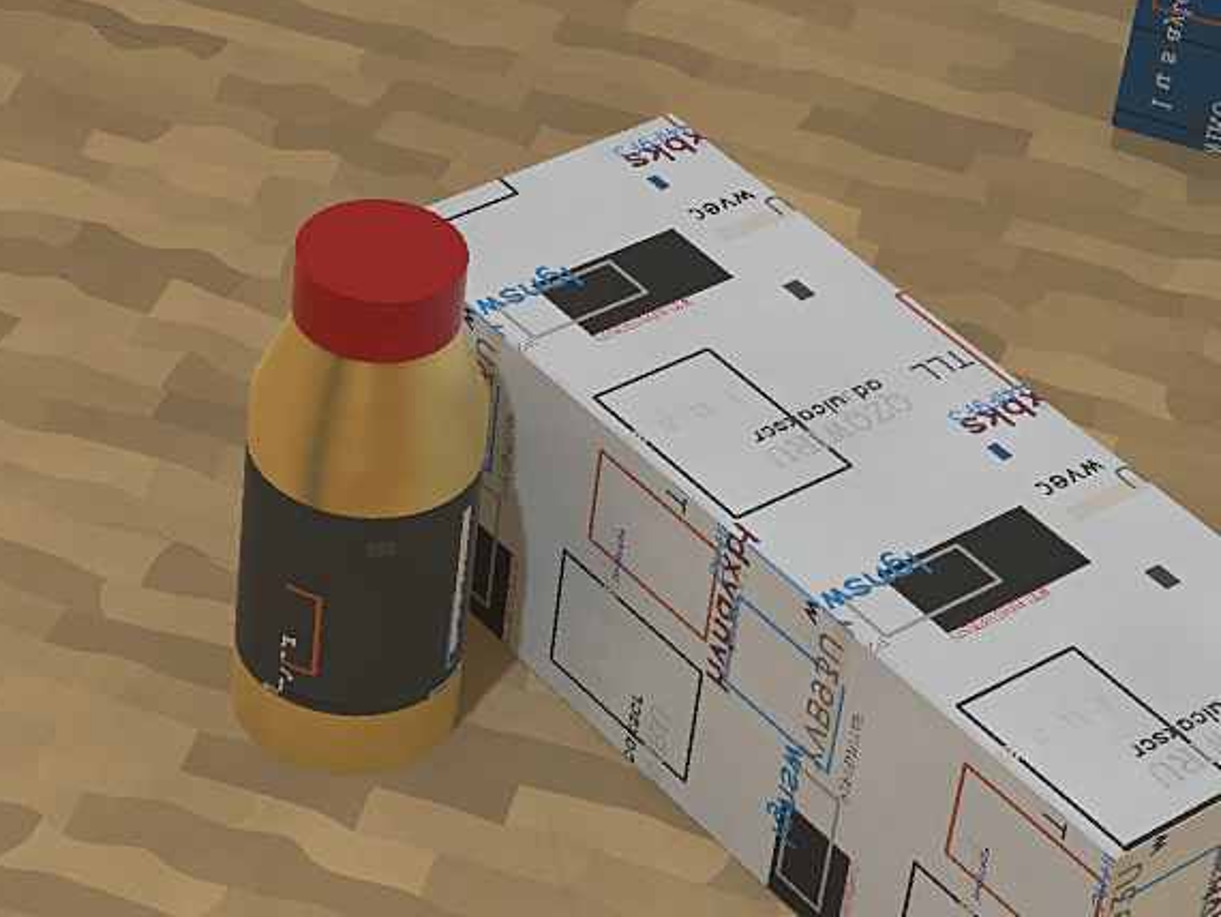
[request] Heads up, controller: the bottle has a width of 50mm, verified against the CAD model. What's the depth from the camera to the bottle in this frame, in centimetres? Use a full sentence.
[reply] Seen from the camera, the bottle lies at a depth of 84.7 cm.
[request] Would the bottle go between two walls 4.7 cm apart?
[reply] No
